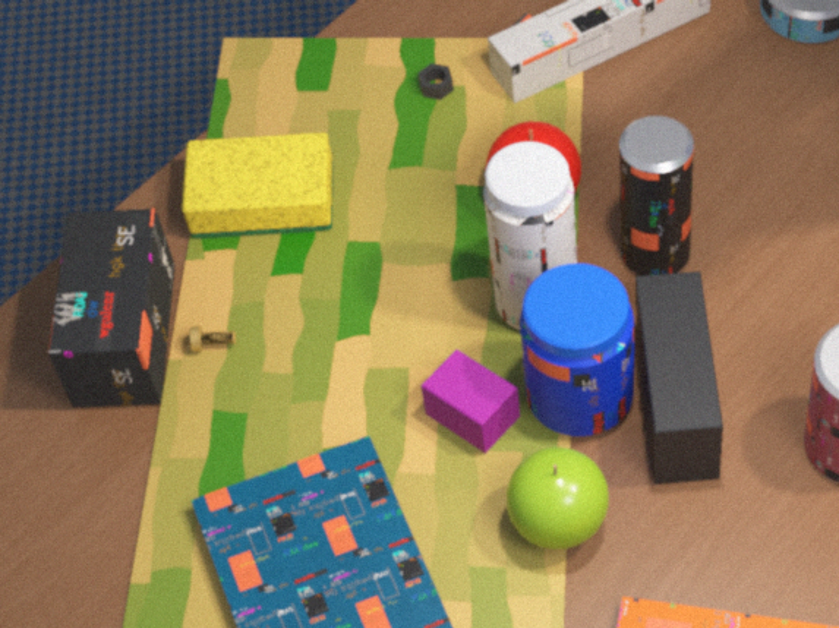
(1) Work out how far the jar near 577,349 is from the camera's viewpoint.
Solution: Around 1.29 m.
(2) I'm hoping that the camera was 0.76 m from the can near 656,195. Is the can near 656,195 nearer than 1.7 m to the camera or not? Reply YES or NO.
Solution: YES.
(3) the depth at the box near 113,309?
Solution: Close to 1.37 m.
